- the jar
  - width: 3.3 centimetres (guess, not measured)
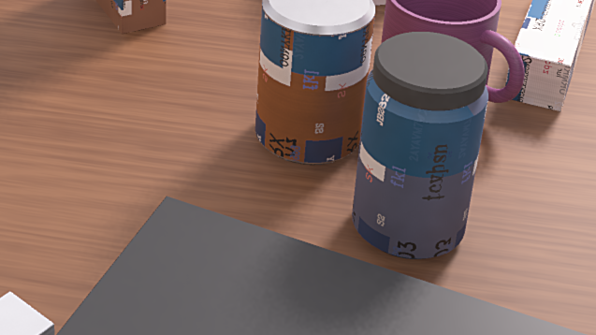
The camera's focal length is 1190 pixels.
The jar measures 6.8 centimetres across.
